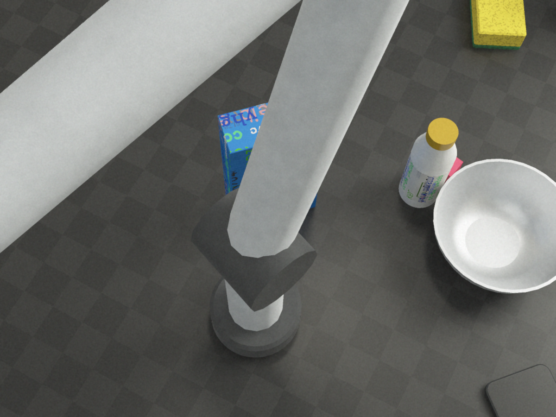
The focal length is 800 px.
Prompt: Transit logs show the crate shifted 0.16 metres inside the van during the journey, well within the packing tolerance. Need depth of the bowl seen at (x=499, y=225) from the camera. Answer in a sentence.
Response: The depth is 0.891 metres.

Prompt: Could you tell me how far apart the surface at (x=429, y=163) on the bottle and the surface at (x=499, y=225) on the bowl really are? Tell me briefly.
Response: Roughly 0.138 metres in a straight line.

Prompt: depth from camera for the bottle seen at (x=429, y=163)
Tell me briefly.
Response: Somewhere near 0.811 metres.

